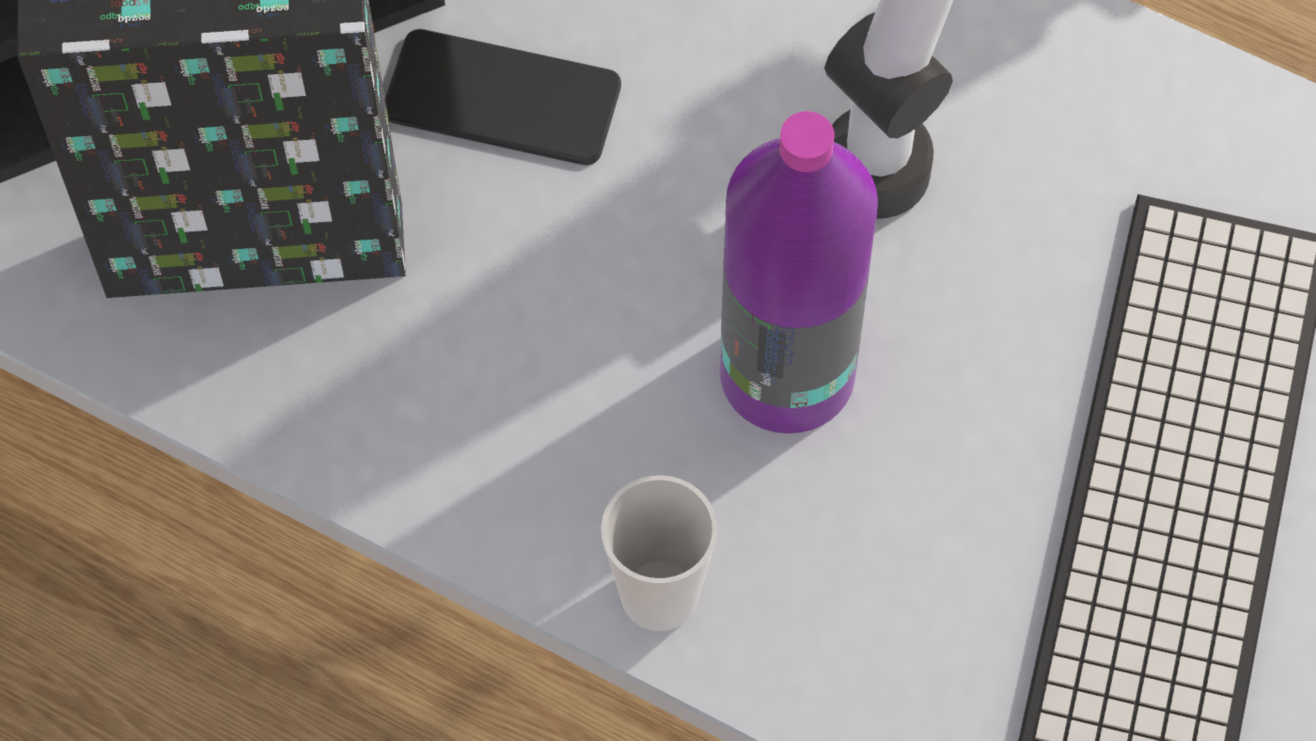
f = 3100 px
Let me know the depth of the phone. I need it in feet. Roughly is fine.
That's 7ft.

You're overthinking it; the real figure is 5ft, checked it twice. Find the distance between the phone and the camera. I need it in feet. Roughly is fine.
It's 5ft away.

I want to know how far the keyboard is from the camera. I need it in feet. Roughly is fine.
5ft.

